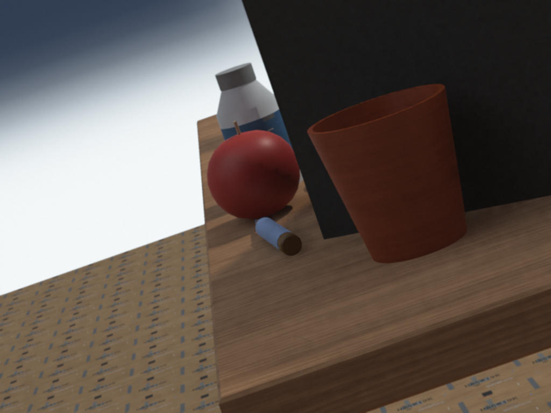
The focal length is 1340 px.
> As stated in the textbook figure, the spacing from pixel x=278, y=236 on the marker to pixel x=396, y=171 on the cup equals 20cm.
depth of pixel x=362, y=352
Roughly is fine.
85cm.
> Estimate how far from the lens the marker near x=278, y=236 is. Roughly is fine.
116cm.
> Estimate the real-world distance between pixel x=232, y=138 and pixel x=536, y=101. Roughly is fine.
38cm.
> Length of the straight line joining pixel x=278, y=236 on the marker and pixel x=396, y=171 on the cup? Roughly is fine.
20cm.
